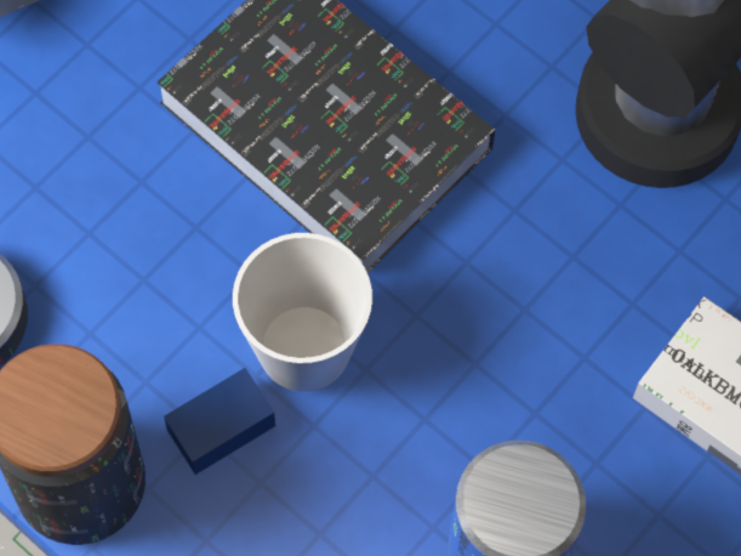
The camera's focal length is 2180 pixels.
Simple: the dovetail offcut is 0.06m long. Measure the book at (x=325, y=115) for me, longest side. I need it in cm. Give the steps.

Depth ≈ 143.5 cm
Opposite edges: (221, 24), (432, 207)
Size in the image = √((432 − 221)² + (207 − 24)²) = 279 px
True size = depth × size in the image ÷ focal length = 143.5 × 279 ÷ 2180 = 18.4 cm
